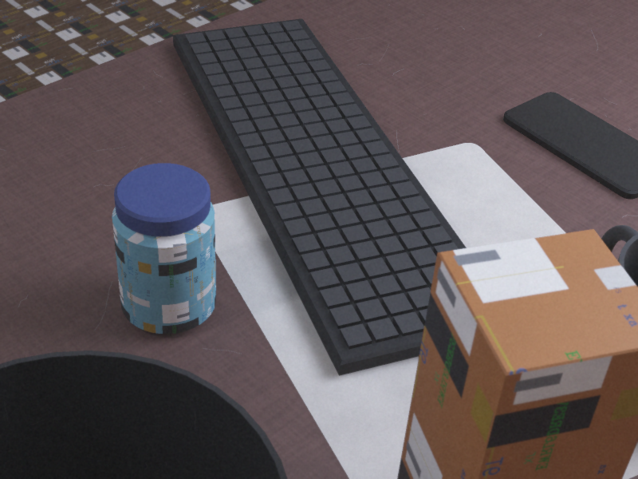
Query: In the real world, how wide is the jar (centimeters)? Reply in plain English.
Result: Approximately 6.2 cm.
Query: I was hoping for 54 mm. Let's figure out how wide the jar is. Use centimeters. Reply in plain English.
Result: About 6.2 cm.
